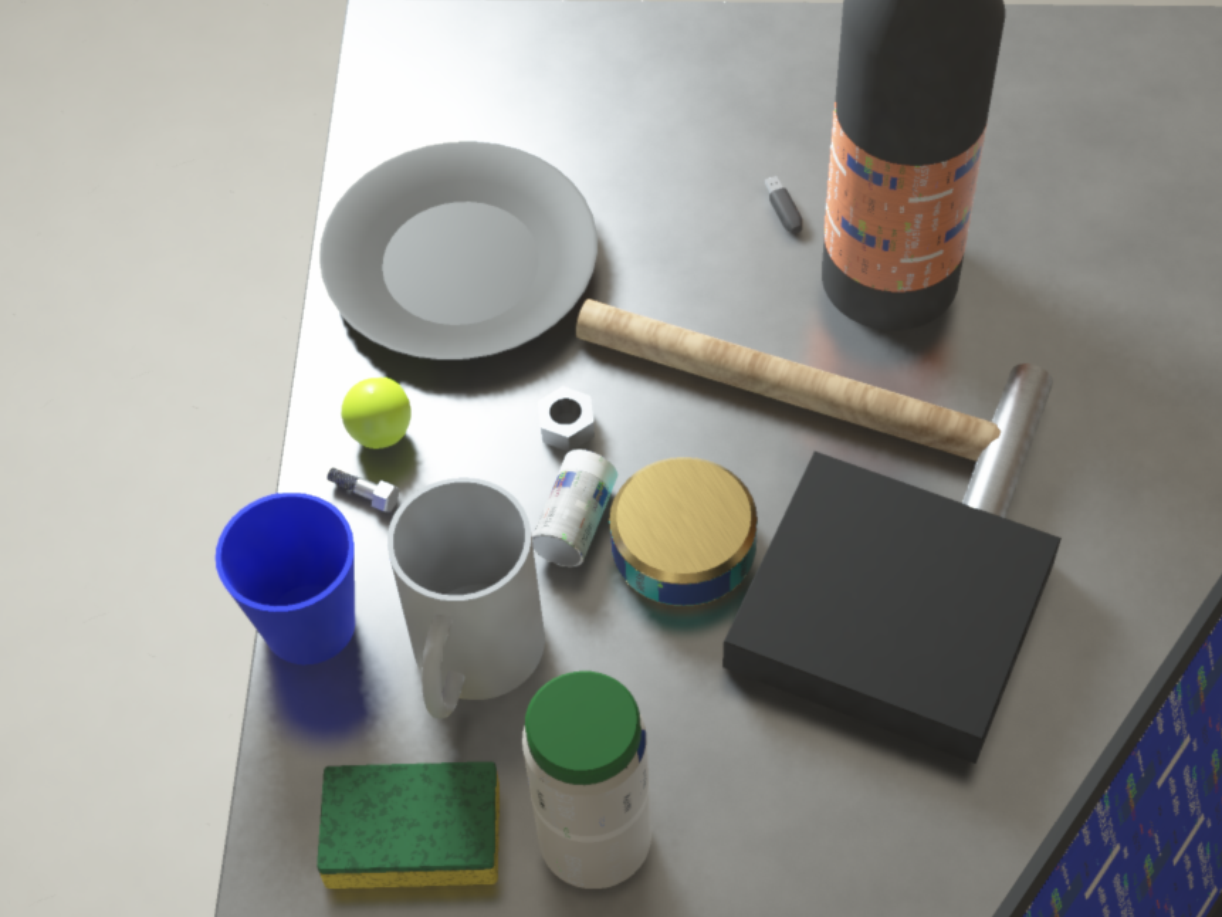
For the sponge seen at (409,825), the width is 65 millimetres.
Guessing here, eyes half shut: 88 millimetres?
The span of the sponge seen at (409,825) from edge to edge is 65 millimetres.
